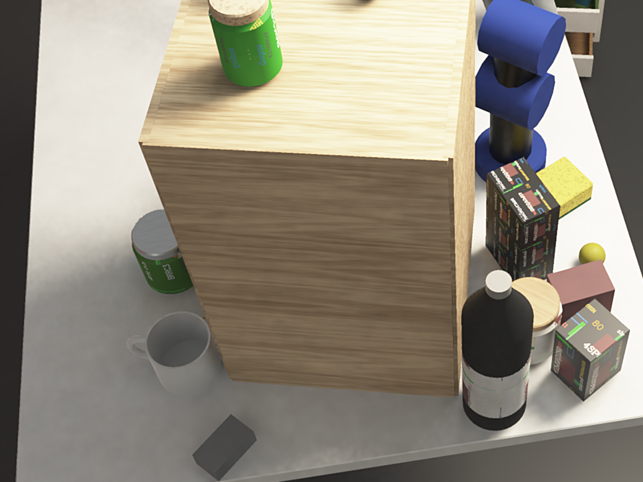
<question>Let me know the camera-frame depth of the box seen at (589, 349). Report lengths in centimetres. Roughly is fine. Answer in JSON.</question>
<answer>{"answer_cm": 146}</answer>
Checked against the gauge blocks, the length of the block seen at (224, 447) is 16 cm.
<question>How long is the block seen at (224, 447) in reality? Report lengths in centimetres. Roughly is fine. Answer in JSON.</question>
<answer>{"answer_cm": 16}</answer>
